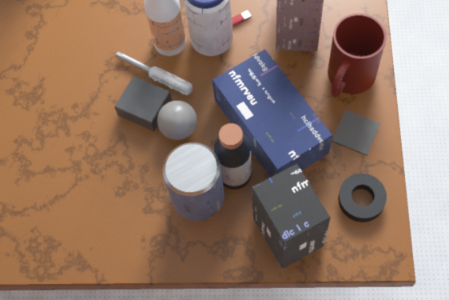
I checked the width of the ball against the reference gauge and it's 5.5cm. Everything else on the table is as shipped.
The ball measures 5.5cm across.
